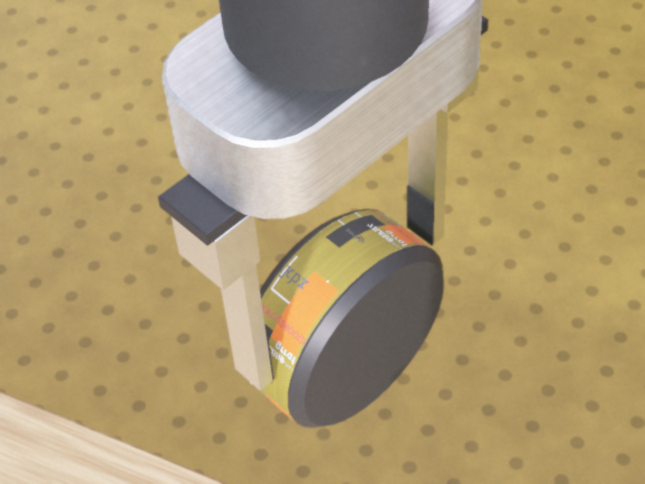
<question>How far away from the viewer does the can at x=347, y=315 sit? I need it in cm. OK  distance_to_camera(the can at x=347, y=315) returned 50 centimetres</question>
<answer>50</answer>
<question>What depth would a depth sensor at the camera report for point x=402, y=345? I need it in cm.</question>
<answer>55.2</answer>
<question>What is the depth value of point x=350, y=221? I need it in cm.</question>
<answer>52</answer>
